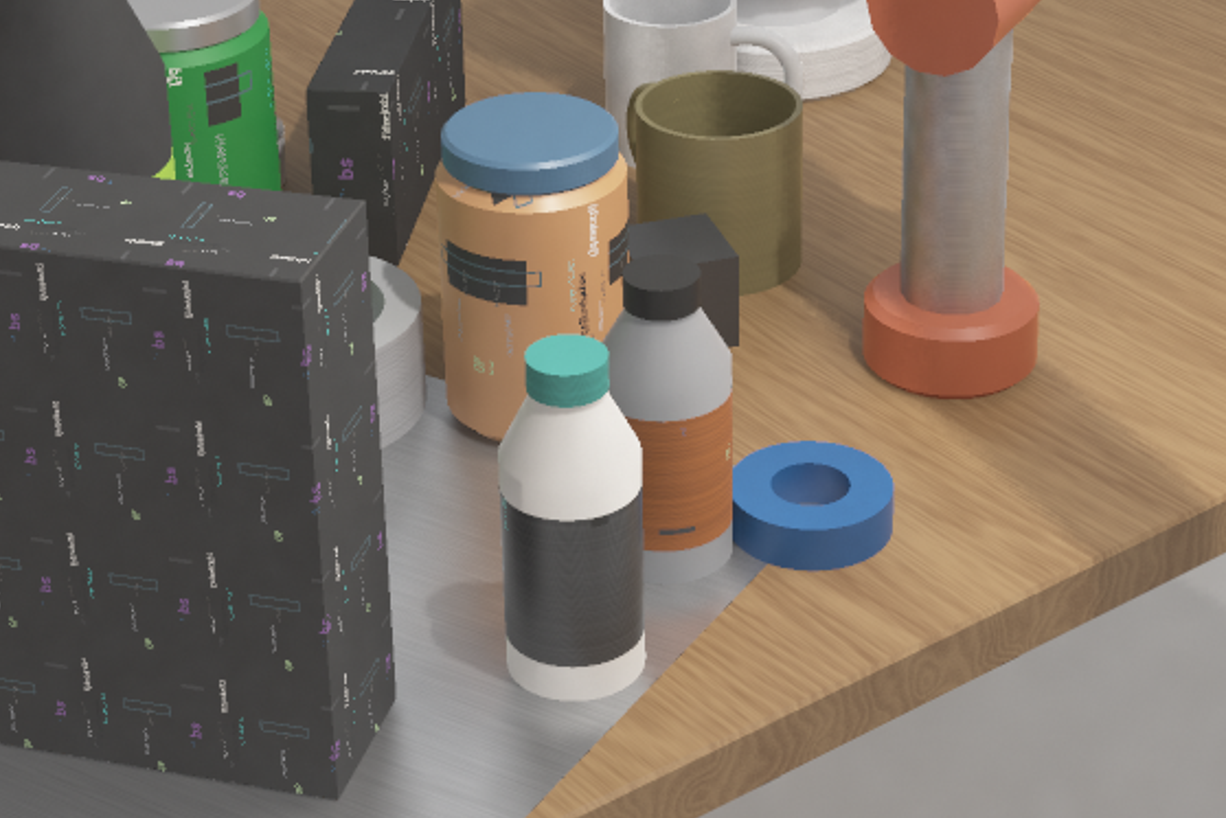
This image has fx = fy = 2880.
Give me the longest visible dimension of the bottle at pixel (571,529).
13.8 centimeters
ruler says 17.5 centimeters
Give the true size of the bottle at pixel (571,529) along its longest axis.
17.5 centimeters
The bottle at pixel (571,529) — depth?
130.4 centimeters
